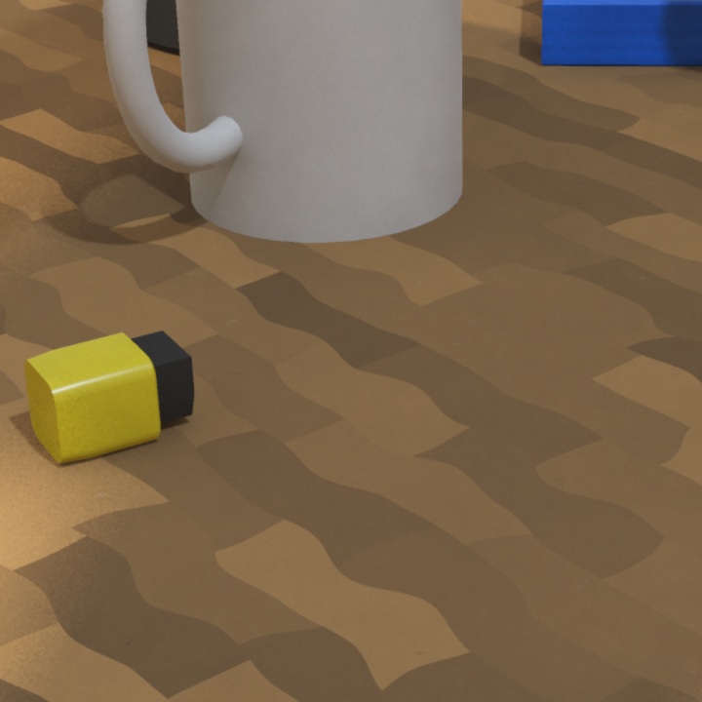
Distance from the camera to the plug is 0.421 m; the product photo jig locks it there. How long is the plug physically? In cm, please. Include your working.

Depth = 42.1 cm, as given
Endpoints: (30, 414), (192, 373)
Span in the image = √((192 − 30)² + (414 − 373)²) = 167 px
Focal length ≈ 1800 px
True span = depth × span in the image / focal length = 42.1 × 167 / 1800 = 3.9 cm
